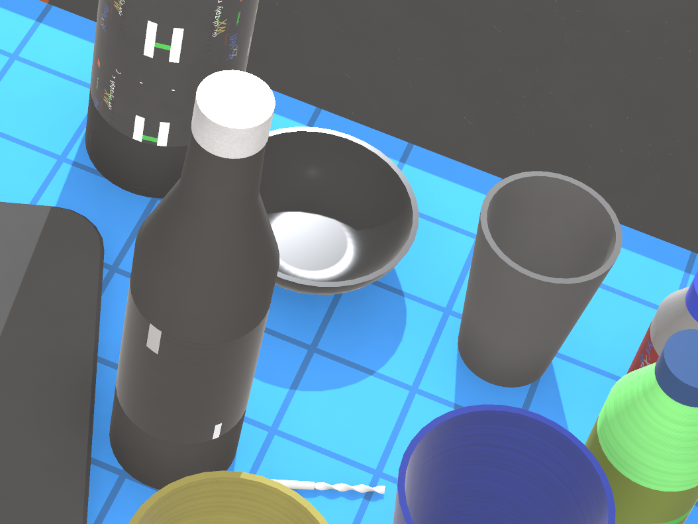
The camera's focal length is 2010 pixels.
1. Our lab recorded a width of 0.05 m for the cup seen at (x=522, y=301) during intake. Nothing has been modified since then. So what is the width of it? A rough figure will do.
0.05 m
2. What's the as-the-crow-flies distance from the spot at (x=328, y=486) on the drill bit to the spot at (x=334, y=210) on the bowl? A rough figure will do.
Straight line: 0.14 m.
